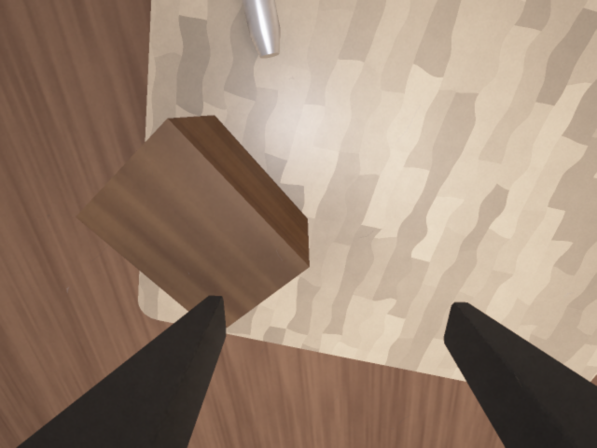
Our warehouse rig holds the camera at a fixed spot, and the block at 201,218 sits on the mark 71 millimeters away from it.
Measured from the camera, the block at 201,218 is 71 millimeters away.
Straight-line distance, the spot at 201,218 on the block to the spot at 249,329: 74 millimeters.
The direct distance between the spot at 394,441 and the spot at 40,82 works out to 220 millimeters.
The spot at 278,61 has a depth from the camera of 90 millimeters.
